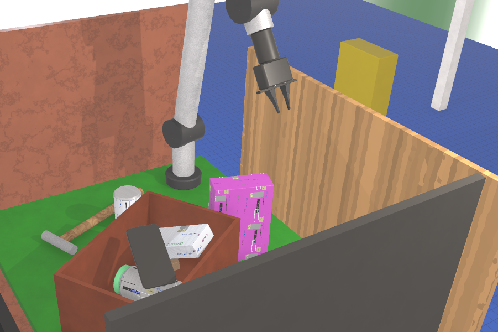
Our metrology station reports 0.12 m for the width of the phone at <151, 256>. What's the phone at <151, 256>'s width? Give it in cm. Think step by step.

Physical span = 12.0 cm (your figure)
There's nothing to calculate: the width is 12.0 cm.
